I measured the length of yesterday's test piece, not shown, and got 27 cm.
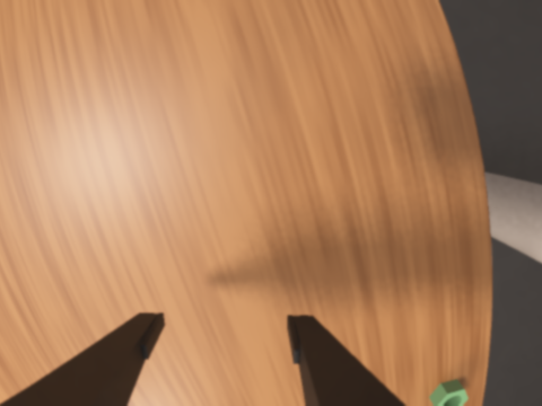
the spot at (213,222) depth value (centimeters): 12.9
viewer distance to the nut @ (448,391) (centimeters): 14
